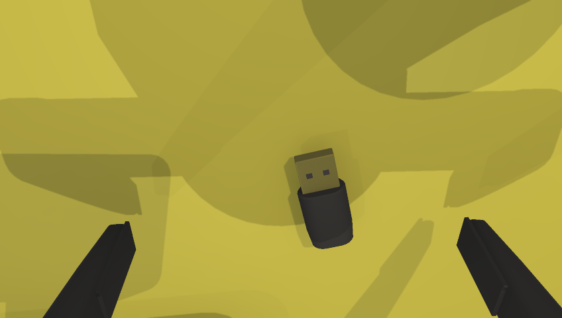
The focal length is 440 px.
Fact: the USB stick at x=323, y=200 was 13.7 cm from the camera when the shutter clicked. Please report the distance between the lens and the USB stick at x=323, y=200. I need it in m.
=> 0.137 metres.
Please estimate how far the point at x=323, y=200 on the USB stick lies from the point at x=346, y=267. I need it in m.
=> 0.04 metres.
